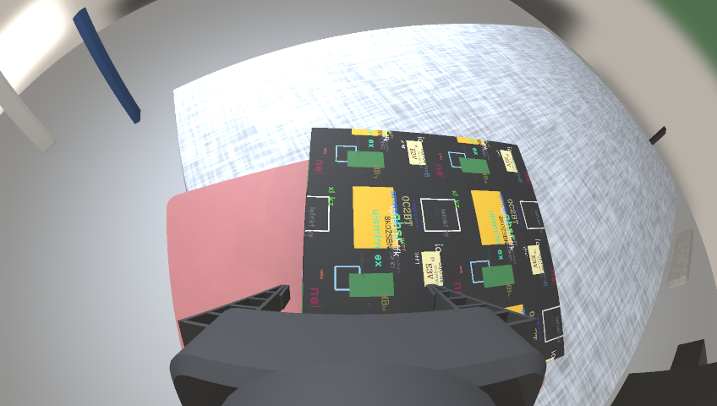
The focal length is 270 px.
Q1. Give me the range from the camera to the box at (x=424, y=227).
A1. About 19.5 centimeters.

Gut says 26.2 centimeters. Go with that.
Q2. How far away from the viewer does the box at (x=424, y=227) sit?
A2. About 19.5 centimeters.

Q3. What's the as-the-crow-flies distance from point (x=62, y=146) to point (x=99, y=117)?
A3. About 43 centimeters.

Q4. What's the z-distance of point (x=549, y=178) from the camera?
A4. About 27.6 centimeters.

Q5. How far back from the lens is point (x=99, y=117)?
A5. About 126.8 centimeters.

